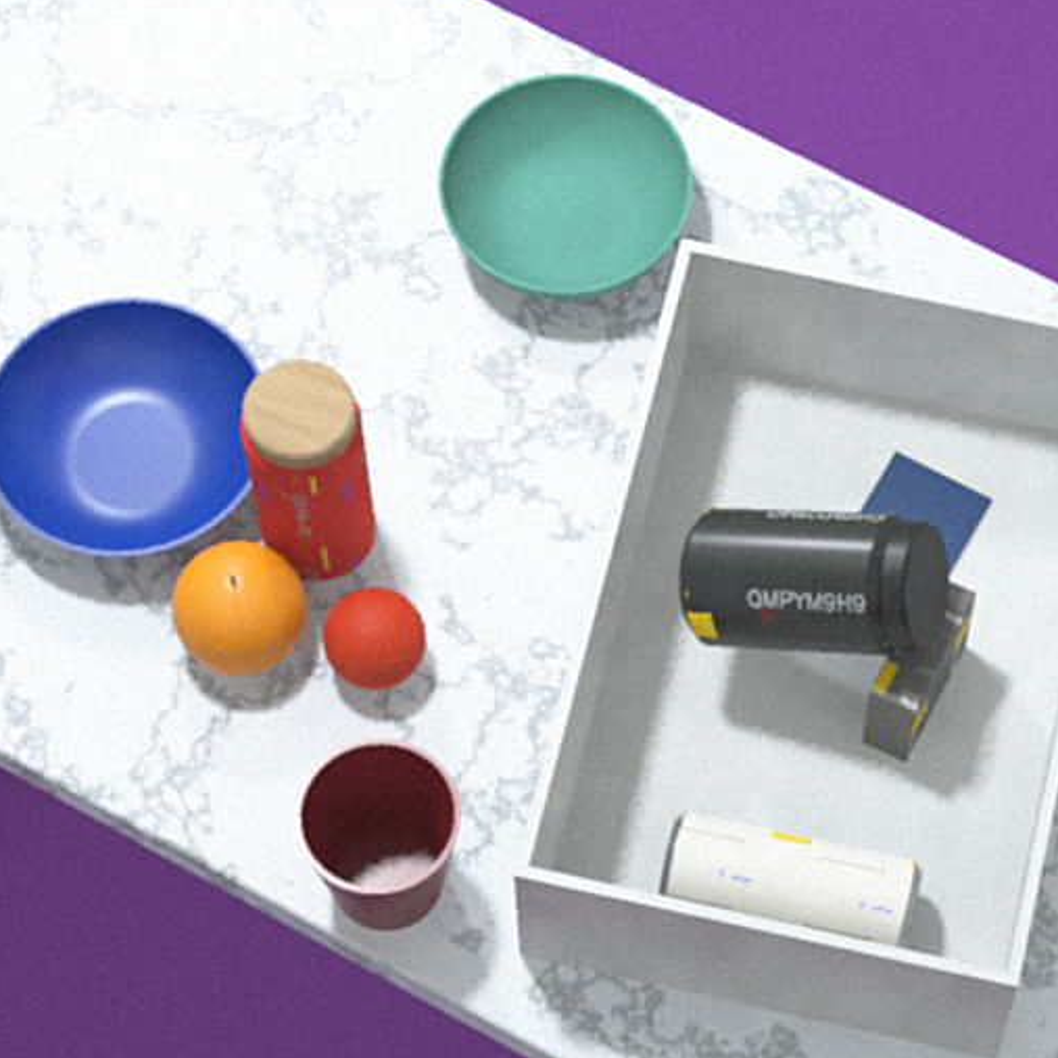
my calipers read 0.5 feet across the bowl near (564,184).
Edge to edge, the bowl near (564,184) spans 0.5 feet.
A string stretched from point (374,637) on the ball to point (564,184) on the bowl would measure 1.1 feet.
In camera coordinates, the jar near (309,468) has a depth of 7 feet.
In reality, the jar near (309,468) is 0.2 feet wide.
